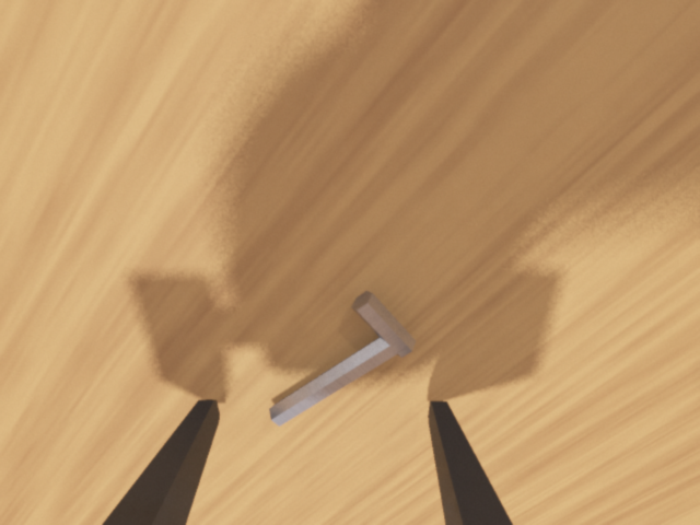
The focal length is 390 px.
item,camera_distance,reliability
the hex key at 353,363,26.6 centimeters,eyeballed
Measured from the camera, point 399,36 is 7.7 centimeters away.
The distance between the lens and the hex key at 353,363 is 10.8 centimeters.
